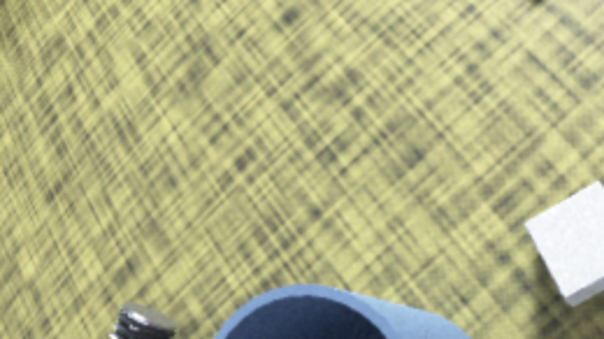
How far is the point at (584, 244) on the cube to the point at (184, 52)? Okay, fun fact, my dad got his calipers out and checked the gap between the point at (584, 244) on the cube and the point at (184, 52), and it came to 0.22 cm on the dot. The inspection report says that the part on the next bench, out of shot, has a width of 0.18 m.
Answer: About 0.22 m, going by the photo. Is 0.22 cm a typo?
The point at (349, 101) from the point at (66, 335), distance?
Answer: 0.18 m
